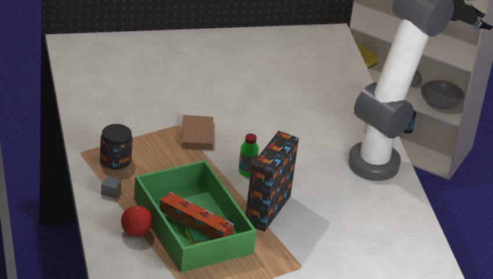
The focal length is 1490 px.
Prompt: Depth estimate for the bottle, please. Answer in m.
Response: 3.94 m

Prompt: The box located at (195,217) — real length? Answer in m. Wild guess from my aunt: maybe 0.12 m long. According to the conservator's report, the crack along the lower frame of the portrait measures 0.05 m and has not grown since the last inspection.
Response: 0.2 m

